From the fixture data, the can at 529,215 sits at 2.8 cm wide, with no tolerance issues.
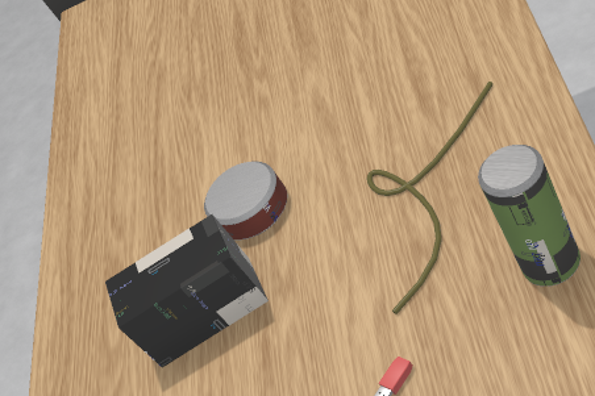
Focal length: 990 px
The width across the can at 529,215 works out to 2.8 cm.
